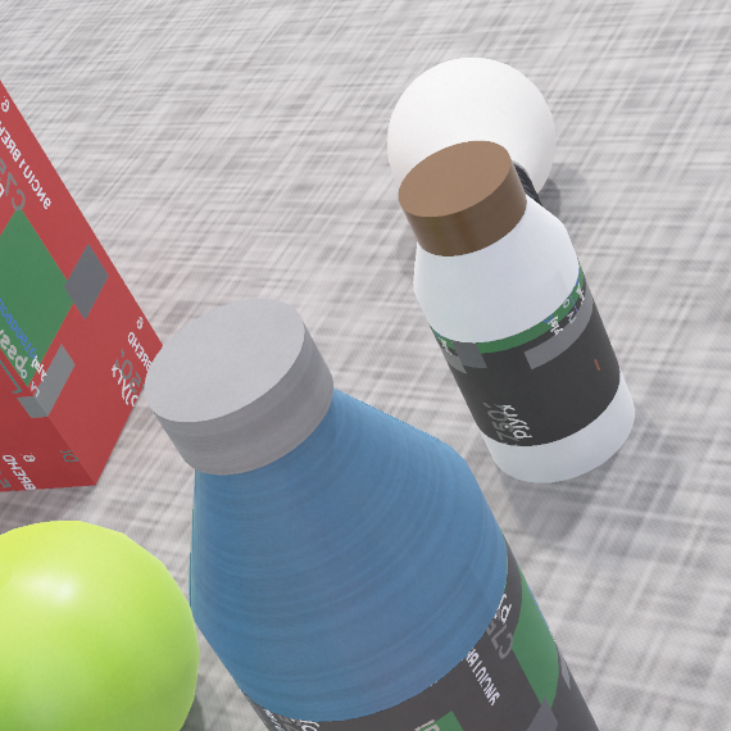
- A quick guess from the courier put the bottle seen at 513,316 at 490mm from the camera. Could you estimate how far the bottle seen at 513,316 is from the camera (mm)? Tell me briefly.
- The distance between the lens and the bottle seen at 513,316 is 418mm.
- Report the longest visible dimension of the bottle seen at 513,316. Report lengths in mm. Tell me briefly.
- The span of the bottle seen at 513,316 along its longest direction is 98mm.
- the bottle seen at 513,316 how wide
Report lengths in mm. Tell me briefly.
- In reality, the bottle seen at 513,316 is 42mm wide.
